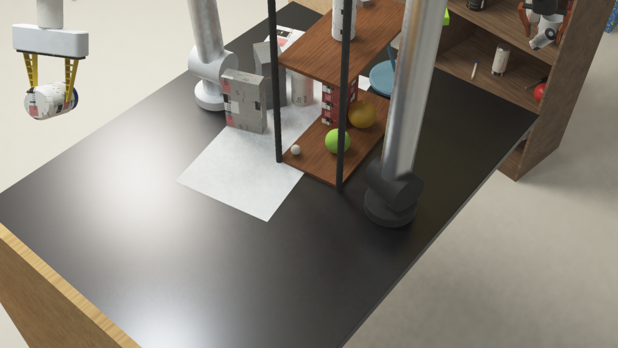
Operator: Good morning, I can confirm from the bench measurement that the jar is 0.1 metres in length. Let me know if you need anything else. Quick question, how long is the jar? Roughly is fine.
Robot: The true length of the jar, not its pixel size, is 0.1 metres.
